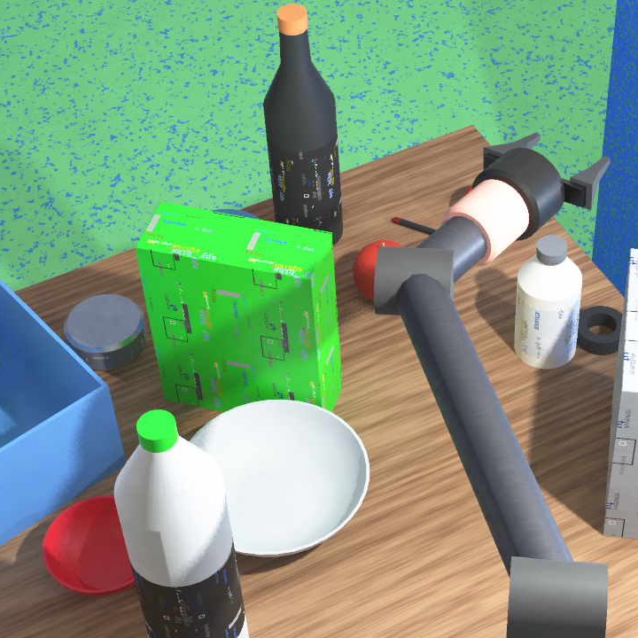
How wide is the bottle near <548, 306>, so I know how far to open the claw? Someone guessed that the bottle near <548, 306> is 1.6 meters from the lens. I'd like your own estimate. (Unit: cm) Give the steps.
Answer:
Distance from the camera: about 161.1 cm
Endpoints: (516, 299), (579, 304)
Apparent size = sqrt((579 - 516)^2 + (304 - 299)^2) = 63 px
Focal length: about 1600 px
Actual size = distance from the camera * apparent size / focal length = 161.1 * 63 / 1600 = 6.3 cm
